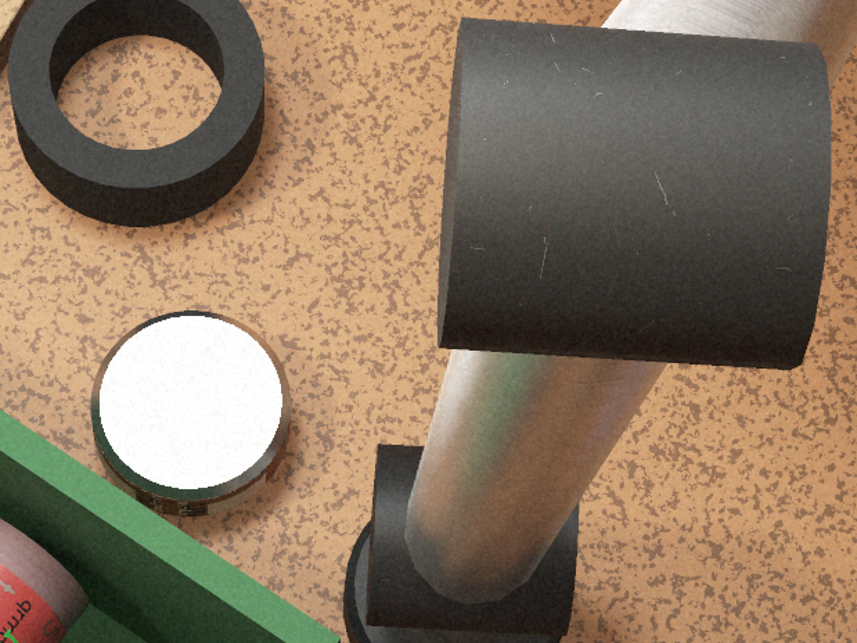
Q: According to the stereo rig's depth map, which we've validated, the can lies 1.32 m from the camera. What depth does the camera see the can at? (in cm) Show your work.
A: Depth ≈ 132.0 cm, as given
No estimate is needed, so the answer is 132.0 cm.
